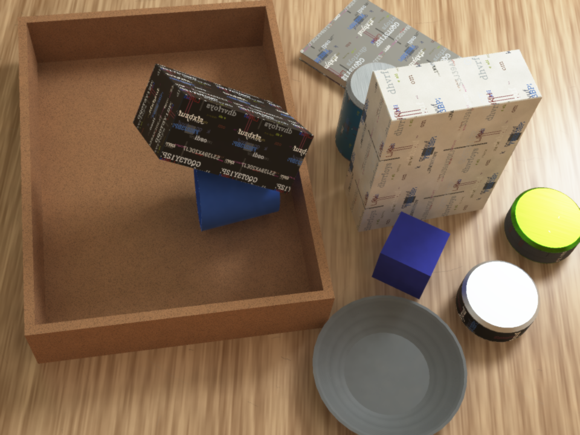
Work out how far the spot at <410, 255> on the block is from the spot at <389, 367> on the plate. About 11.9 cm
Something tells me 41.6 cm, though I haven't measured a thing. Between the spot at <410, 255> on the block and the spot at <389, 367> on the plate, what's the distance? About 11.9 cm
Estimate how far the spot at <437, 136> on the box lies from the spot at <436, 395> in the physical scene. About 26.5 cm
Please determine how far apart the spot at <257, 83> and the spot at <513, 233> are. About 36.1 cm
